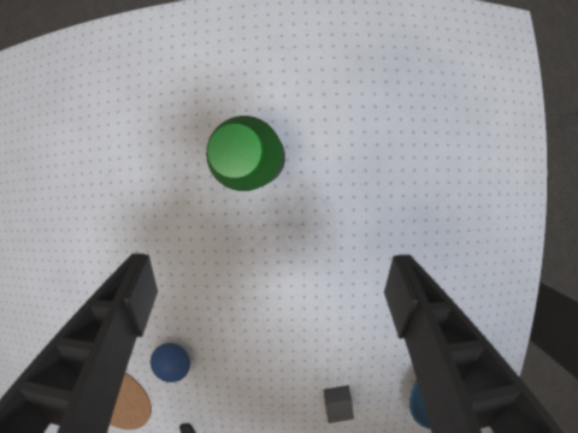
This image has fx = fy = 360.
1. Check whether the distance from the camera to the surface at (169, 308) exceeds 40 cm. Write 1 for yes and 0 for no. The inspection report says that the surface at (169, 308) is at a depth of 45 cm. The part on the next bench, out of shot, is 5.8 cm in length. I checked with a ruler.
1
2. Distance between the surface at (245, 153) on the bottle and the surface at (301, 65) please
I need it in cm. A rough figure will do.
20
